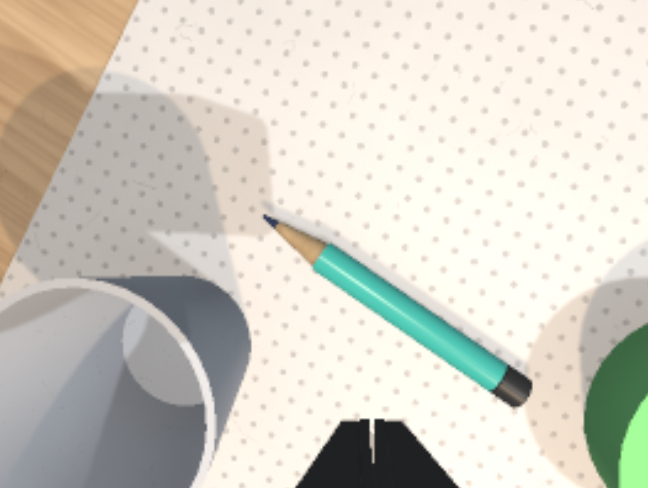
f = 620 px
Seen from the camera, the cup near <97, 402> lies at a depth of 10.5 inches.
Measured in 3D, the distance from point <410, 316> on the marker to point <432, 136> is 3 inches.
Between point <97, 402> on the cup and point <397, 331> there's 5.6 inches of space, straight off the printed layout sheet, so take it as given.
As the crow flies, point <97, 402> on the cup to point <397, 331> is 5.6 inches.
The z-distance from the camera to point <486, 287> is 11.4 inches.
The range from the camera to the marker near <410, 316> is 11.1 inches.
